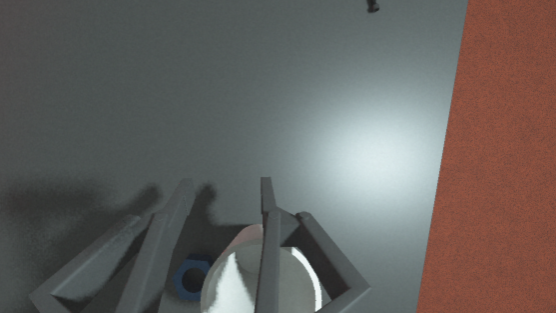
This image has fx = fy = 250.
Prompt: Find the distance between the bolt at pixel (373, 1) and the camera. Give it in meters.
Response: 0.252

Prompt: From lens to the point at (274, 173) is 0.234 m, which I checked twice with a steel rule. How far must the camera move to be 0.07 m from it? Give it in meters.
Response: 0.164

